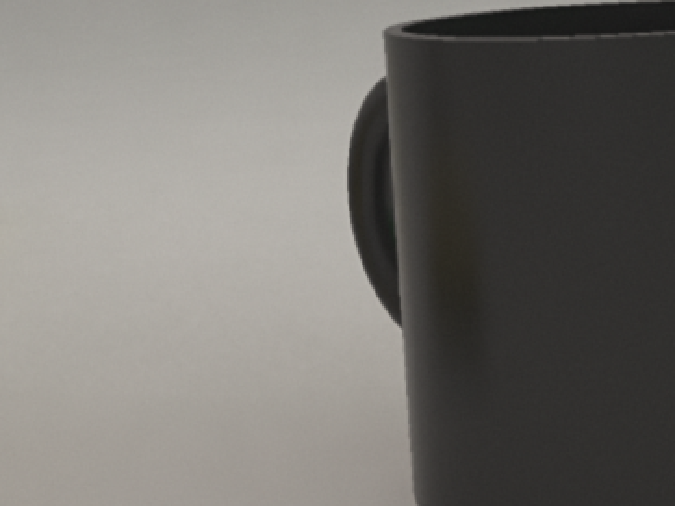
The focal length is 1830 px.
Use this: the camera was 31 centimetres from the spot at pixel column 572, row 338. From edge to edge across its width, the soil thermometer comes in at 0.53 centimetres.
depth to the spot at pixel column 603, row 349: 31 centimetres
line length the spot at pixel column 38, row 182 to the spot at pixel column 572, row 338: 53 centimetres
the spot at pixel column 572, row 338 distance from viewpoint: 31 centimetres
